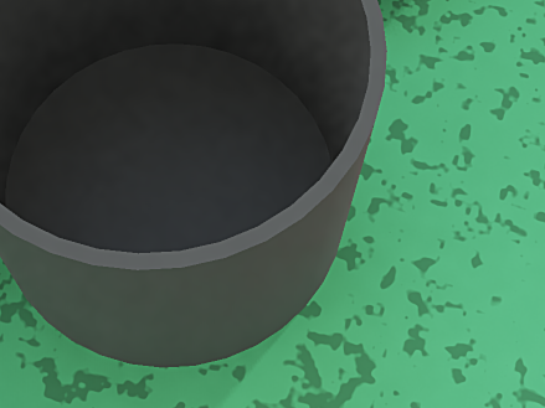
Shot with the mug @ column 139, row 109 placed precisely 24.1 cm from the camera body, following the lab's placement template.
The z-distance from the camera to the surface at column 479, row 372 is 22.7 cm.
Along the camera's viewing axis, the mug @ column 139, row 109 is 24.1 cm out.
